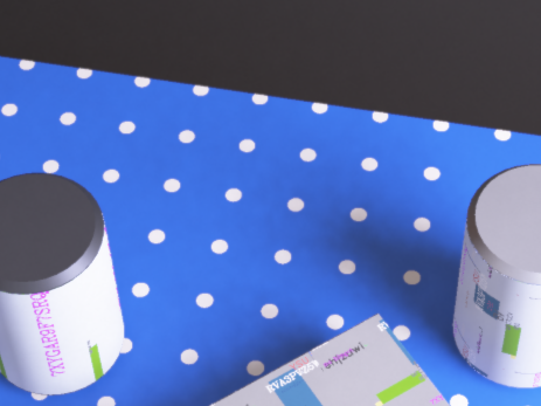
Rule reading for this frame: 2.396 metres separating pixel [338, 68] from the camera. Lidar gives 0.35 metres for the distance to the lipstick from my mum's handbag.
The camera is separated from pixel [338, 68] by 2.396 metres.
